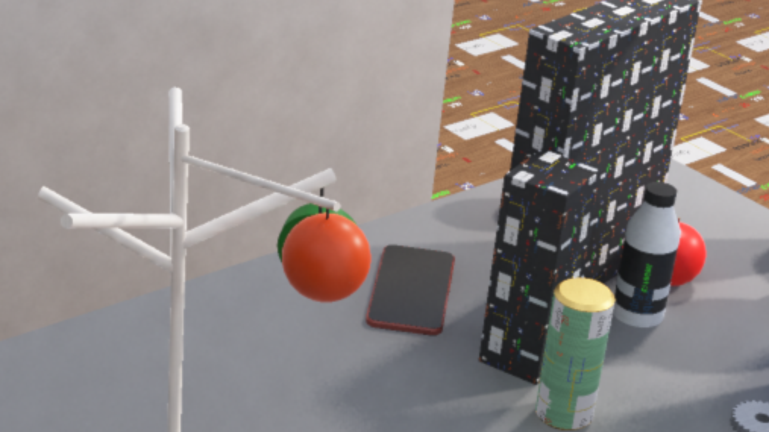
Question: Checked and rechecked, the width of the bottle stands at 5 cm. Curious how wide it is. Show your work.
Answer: Real size = 5.0 cm (as stated)
Answer: 5.0 cm
